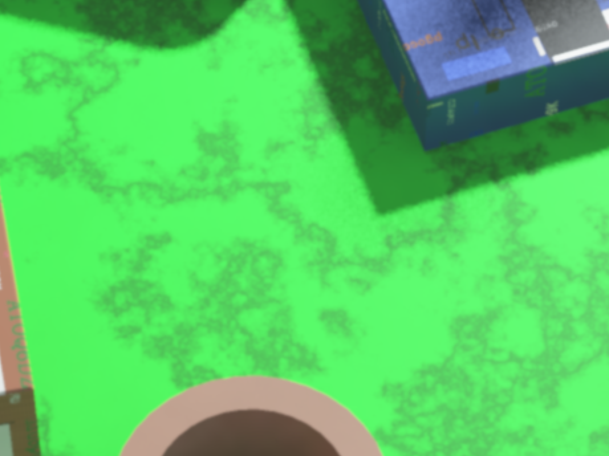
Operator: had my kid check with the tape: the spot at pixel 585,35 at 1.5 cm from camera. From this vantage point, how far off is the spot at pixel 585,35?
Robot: It looks closer to 1.5m, so I'd double-check that 1.5 cm.
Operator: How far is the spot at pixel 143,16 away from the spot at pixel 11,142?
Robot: 0.08m
